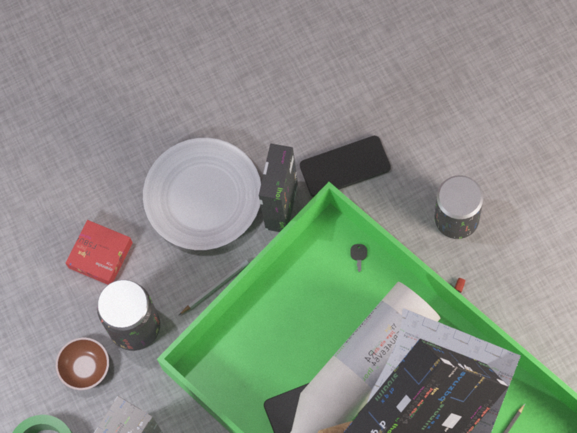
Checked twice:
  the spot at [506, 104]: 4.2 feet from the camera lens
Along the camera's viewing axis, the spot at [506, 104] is 4.2 feet out.
